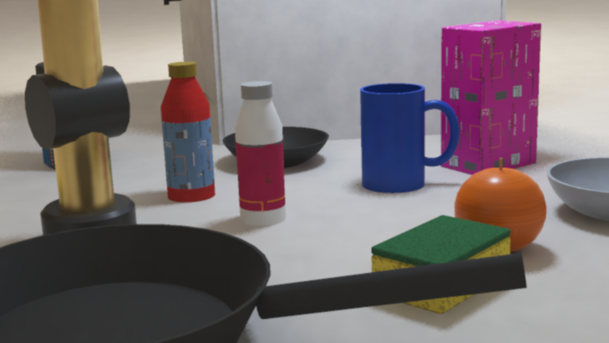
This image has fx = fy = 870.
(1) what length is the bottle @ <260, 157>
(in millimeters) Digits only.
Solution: 139
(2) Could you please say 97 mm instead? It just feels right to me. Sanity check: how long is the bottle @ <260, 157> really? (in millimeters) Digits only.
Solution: 139
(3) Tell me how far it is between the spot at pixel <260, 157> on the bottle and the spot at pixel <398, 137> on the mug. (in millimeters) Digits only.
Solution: 171
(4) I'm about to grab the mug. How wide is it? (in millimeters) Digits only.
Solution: 105
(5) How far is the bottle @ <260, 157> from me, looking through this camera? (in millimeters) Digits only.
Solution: 829
